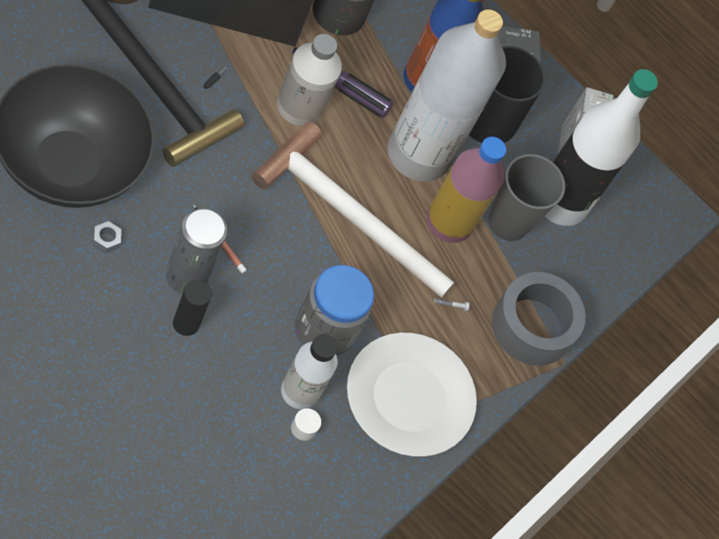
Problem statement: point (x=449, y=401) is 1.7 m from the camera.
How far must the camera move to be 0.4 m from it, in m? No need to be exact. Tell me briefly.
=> It works out to 1.3 m.
